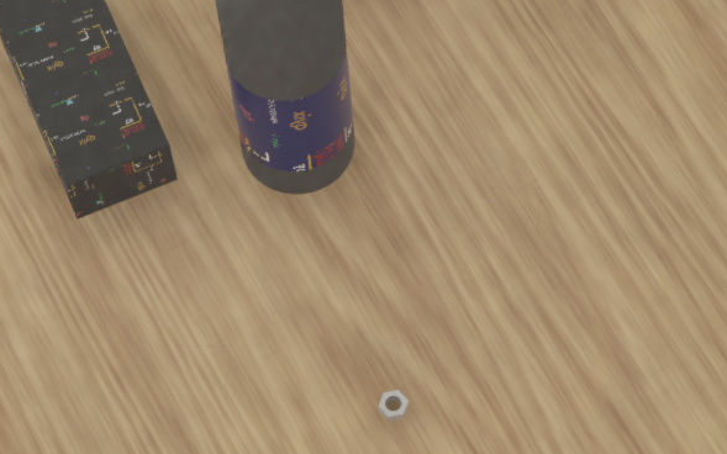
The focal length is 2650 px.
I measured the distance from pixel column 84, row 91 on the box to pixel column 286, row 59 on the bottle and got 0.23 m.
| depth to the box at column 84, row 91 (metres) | 1.98 |
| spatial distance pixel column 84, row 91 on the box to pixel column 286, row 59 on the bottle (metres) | 0.23 |
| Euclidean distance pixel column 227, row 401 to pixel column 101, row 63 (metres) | 0.27 |
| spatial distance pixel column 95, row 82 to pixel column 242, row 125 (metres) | 0.12 |
